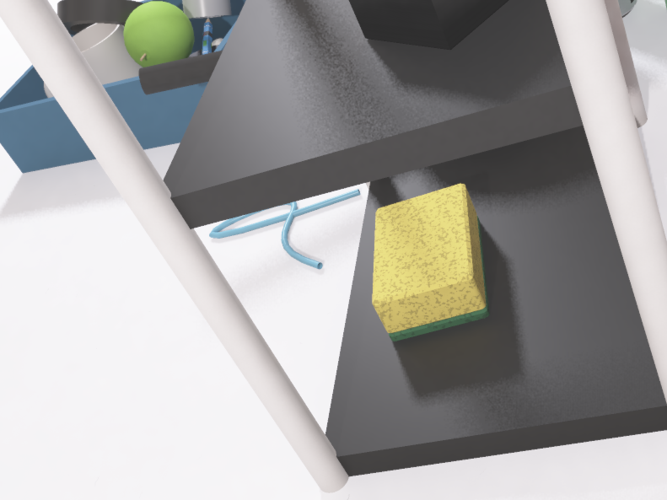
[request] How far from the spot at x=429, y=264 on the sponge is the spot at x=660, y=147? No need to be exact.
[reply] around 19 cm
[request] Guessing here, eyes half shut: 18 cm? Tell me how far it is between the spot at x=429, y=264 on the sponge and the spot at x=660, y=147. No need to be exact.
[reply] around 19 cm
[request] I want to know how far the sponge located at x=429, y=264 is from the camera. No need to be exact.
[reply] around 53 cm
